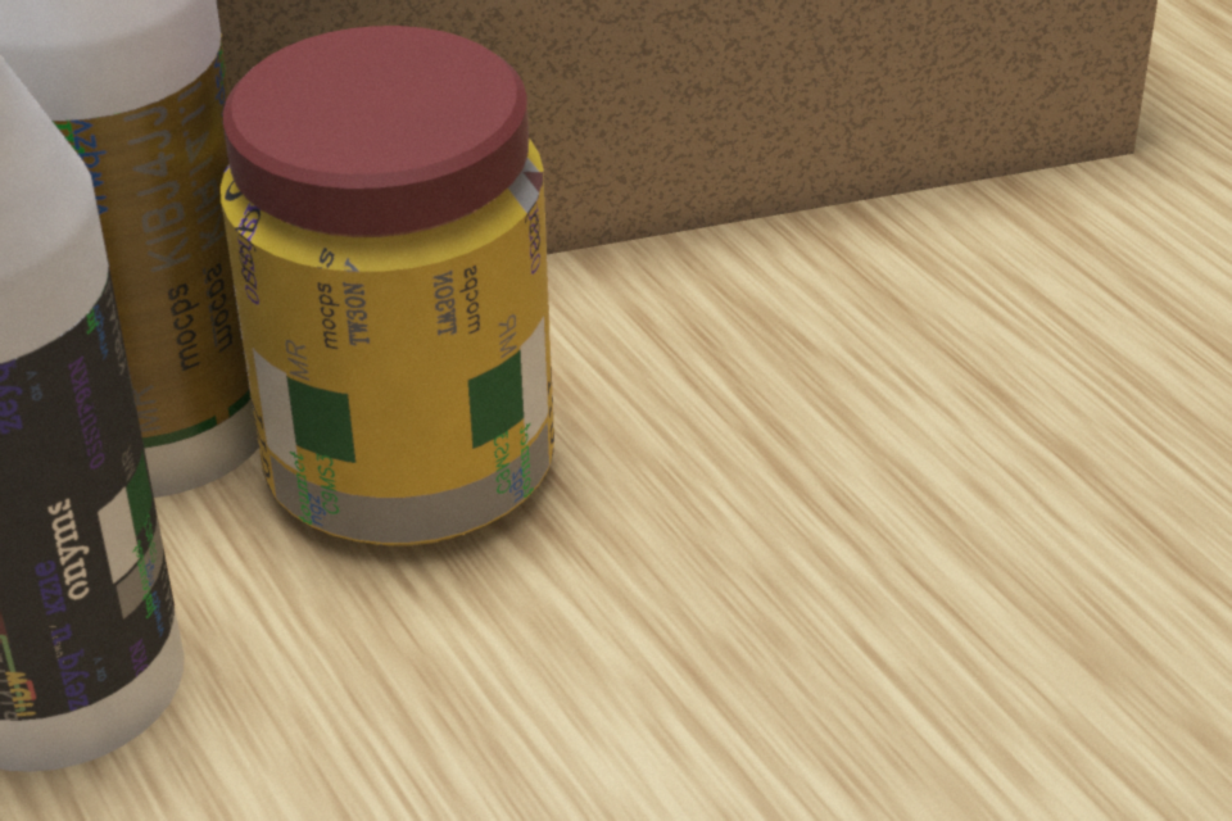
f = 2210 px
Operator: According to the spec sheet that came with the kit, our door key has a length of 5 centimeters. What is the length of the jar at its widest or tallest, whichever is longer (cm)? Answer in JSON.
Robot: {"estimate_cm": 11}
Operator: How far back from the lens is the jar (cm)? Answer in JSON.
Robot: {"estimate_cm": 44}
